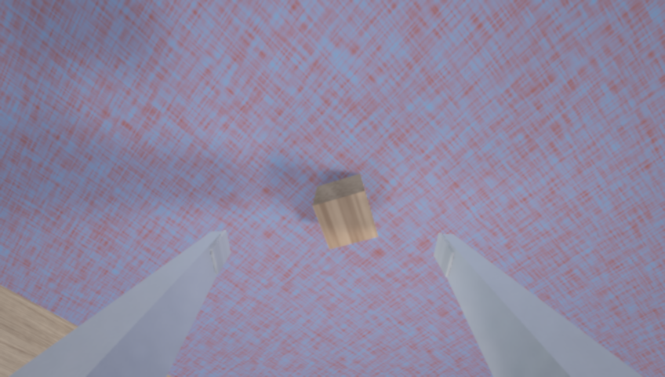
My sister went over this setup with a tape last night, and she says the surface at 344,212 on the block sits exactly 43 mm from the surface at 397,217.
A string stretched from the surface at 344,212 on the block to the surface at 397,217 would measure 43 mm.
